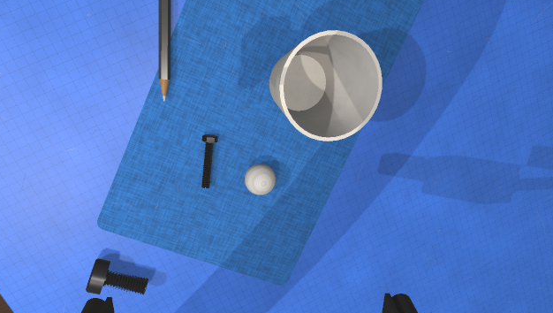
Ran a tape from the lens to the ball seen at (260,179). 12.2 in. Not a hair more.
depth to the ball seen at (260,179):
12.2 in
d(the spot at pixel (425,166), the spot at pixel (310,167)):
4.4 in
